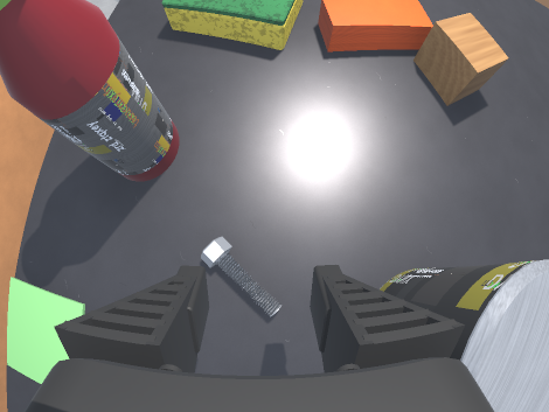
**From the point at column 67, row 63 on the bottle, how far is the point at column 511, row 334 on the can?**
168 millimetres

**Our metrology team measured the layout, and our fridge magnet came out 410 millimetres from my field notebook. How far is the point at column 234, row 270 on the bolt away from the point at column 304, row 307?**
48 millimetres

